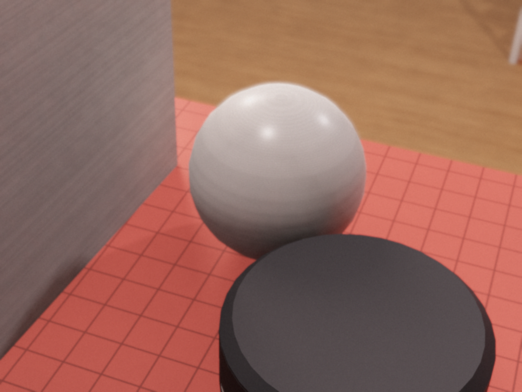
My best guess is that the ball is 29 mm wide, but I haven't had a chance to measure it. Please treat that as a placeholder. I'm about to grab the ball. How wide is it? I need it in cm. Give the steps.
Distance ≈ 30.8 cm
Edges: (190, 193), (360, 140)
Apparent size = √((360 - 190)² + (193 - 140)²) = 178 px
Focal length ≈ 850 px
Physical size = distance · apparent size / focal length = 30.8 · 178 / 850 = 6.4 cm
